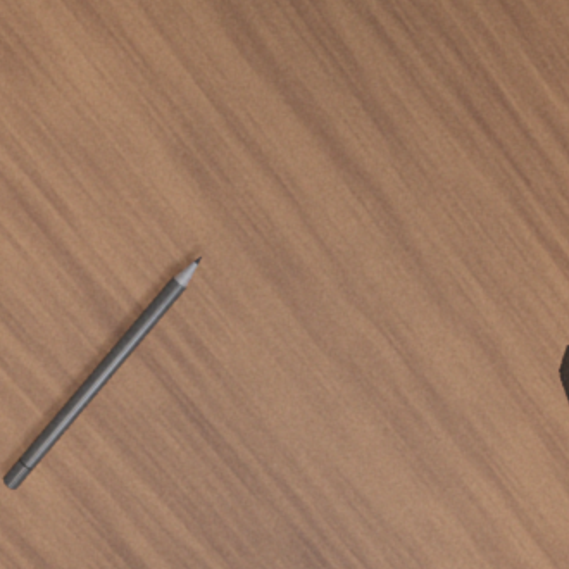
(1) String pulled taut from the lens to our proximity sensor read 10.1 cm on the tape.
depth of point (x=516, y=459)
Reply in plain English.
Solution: Measured from the camera, point (x=516, y=459) is 45.1 cm away.
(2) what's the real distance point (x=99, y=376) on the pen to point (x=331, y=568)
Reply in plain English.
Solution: The Euclidean distance from point (x=99, y=376) on the pen to point (x=331, y=568) measures 15.7 cm.
